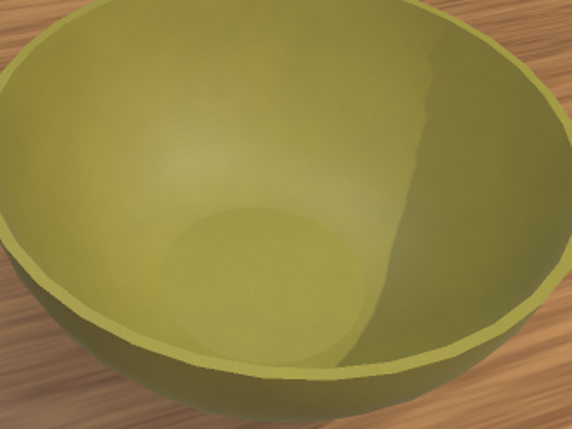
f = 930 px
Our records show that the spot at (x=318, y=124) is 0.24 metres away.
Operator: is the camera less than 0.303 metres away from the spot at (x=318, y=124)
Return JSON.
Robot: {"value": true}
